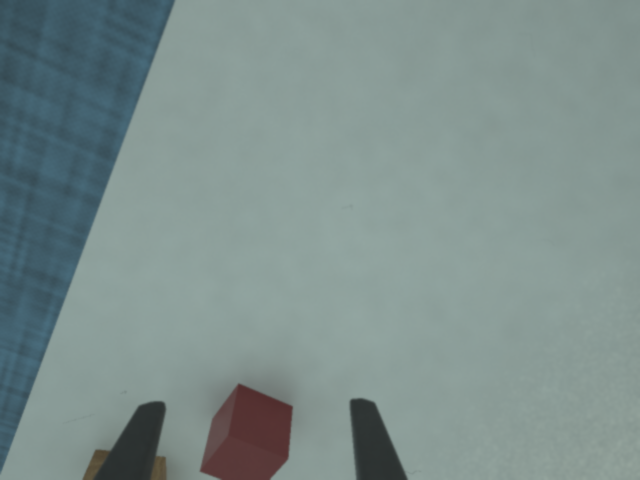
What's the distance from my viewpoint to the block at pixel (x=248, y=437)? Roughly 19.1 cm.
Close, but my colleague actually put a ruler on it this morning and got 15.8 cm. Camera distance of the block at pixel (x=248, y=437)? No need to estimate: it's 15.8 cm.
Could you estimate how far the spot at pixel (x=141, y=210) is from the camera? 13.9 cm.
